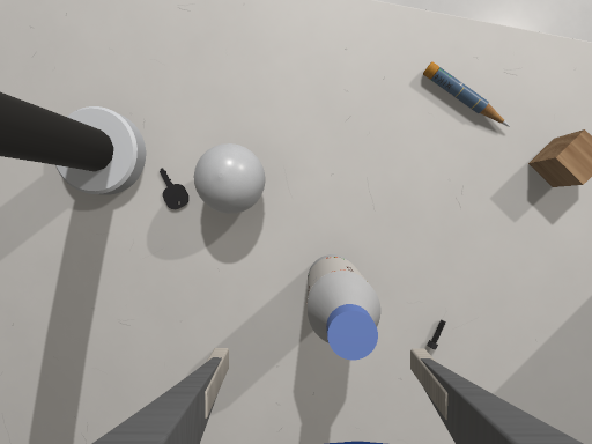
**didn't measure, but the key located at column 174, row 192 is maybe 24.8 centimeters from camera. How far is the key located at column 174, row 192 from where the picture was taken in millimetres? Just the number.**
330

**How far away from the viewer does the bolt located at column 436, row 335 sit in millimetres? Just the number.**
322

